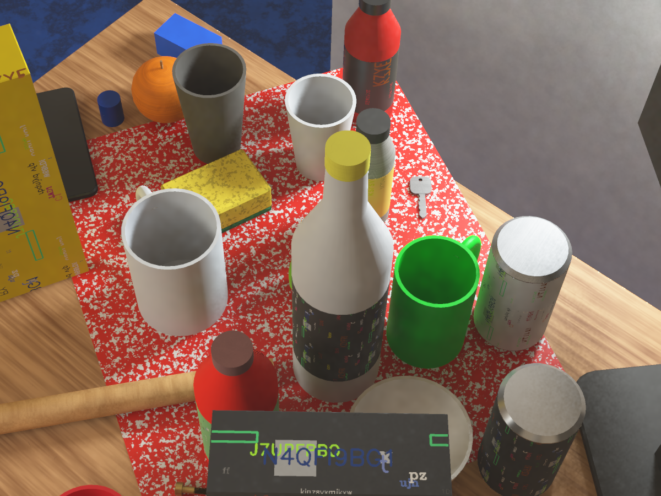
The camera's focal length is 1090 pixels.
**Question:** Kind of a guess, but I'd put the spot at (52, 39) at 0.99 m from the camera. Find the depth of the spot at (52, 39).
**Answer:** Seen from the camera, the spot at (52, 39) lies at a depth of 2.073 m.

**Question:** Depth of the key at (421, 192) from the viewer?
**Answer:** The distance between the lens and the key at (421, 192) is 1.069 m.

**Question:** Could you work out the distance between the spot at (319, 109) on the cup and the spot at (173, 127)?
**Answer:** The direct distance between the spot at (319, 109) on the cup and the spot at (173, 127) works out to 0.157 m.

